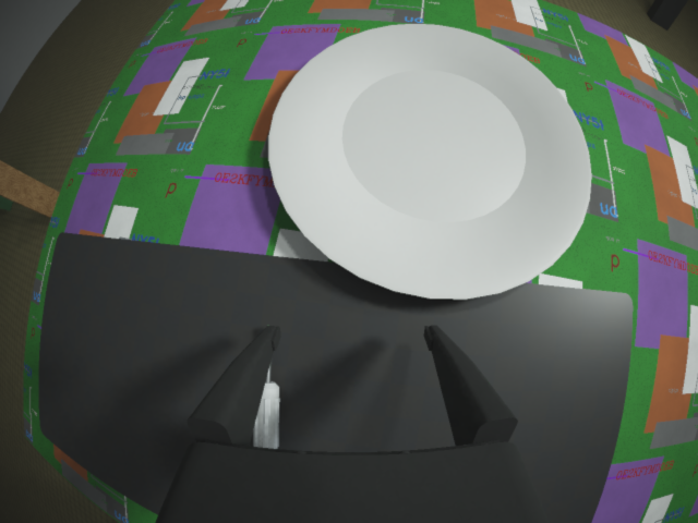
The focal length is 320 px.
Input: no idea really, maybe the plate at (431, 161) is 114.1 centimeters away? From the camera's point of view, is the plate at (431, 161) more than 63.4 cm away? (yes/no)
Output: no
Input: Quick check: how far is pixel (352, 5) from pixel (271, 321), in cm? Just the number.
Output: 35.4
